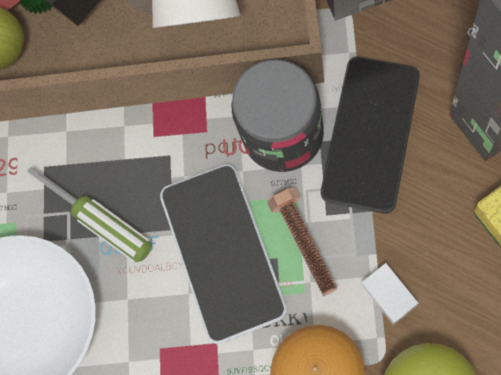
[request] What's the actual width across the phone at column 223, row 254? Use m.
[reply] 0.072 m
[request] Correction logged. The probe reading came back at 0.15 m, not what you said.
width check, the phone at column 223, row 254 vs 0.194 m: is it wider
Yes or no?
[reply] No
